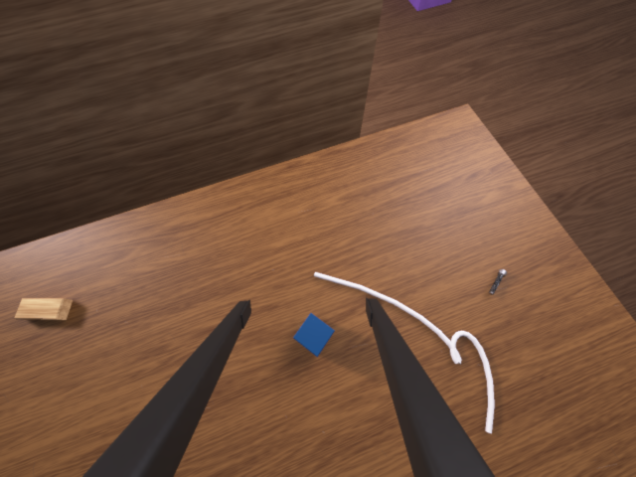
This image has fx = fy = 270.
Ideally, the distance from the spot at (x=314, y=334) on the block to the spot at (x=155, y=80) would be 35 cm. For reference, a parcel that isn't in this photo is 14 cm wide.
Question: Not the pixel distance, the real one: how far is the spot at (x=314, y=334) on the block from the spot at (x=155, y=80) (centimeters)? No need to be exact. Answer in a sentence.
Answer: The Euclidean distance from the spot at (x=314, y=334) on the block to the spot at (x=155, y=80) measures 53 cm.

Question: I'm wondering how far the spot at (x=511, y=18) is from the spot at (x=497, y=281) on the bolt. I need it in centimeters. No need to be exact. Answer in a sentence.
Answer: From the spot at (x=497, y=281) on the bolt to the spot at (x=511, y=18) it is 228 cm.

